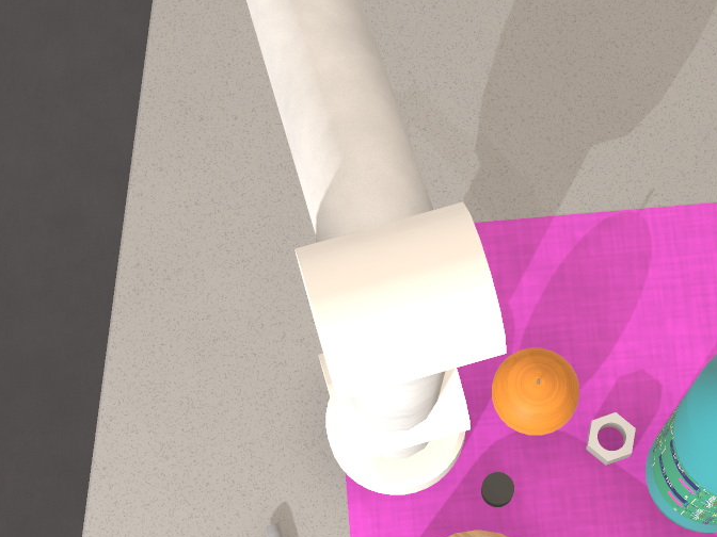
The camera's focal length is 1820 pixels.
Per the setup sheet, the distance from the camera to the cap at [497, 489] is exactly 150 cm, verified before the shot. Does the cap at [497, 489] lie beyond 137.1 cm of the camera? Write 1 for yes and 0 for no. 1
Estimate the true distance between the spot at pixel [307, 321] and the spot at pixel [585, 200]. It comes to 26.3 cm.
